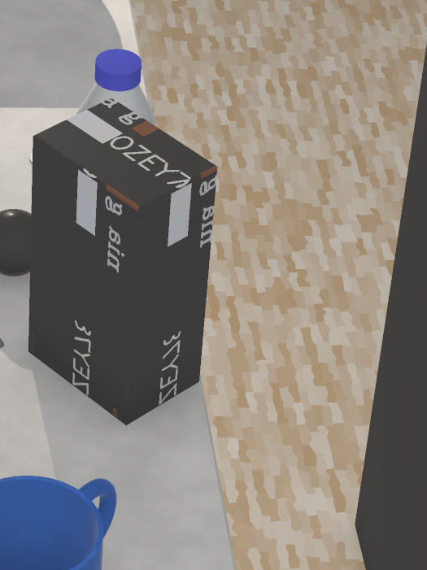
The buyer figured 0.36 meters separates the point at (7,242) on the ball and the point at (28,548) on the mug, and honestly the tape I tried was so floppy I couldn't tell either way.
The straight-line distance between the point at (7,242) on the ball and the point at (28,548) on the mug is 0.27 meters.
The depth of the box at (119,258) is 1.38 meters.
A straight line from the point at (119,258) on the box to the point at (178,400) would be 0.13 meters long.
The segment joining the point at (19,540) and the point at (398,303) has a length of 1.18 meters.
